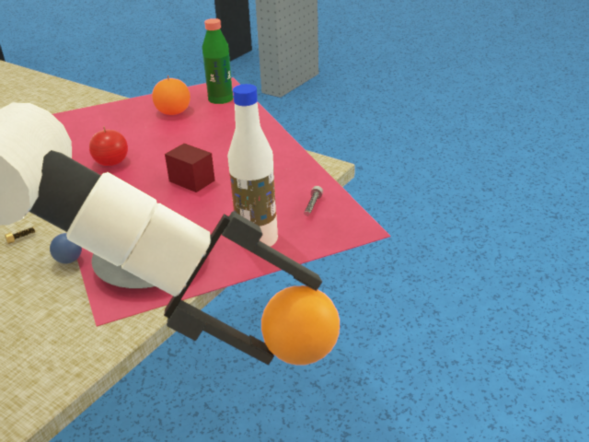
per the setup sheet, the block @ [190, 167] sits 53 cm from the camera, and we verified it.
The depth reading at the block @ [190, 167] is 53 cm.
